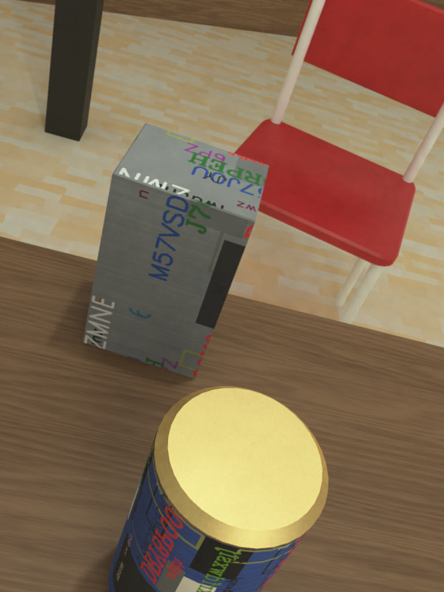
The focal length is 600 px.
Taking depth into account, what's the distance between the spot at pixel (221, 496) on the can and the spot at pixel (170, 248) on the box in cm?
Approximately 16.1 centimetres.
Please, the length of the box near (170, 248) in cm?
Approximately 14.4 centimetres.
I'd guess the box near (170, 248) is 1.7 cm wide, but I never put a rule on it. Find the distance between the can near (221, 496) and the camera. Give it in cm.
Approximately 20.2 centimetres.
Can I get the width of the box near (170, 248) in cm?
Approximately 7.6 centimetres.
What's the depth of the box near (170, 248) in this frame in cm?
Approximately 33 centimetres.
